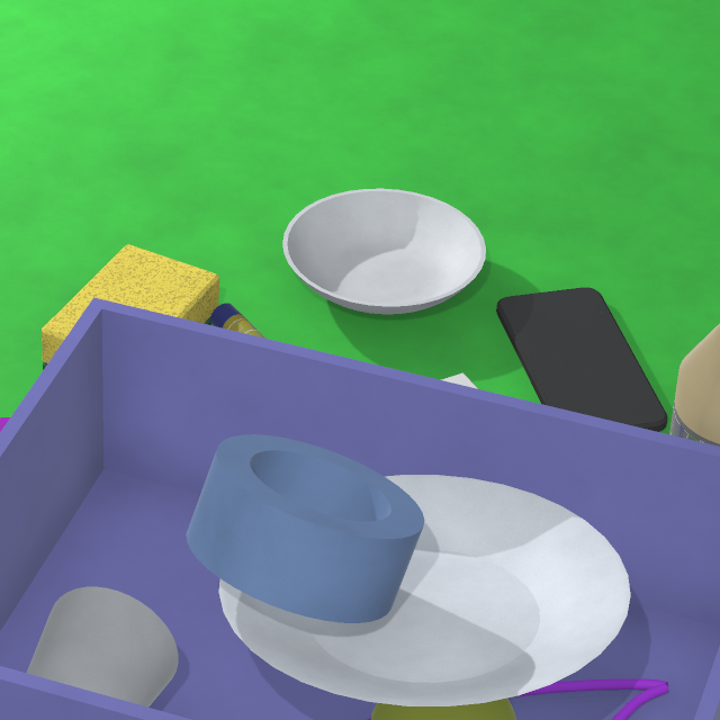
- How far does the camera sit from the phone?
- 1.76 m
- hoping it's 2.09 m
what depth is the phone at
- 1.76 m
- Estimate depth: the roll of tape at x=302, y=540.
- 1.4 m
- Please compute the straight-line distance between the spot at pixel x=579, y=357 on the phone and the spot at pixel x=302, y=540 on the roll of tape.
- 0.41 m
